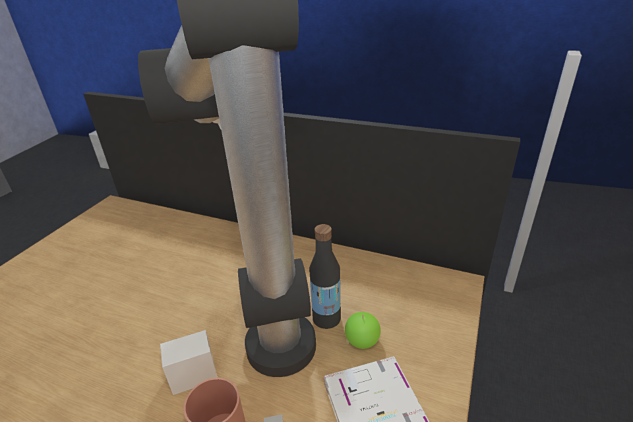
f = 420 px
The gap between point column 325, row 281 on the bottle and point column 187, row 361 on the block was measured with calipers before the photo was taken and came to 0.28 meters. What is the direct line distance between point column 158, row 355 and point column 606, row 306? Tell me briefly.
2.015 meters
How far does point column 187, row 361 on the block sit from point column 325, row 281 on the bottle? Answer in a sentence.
No need to estimate: it's 0.28 meters.
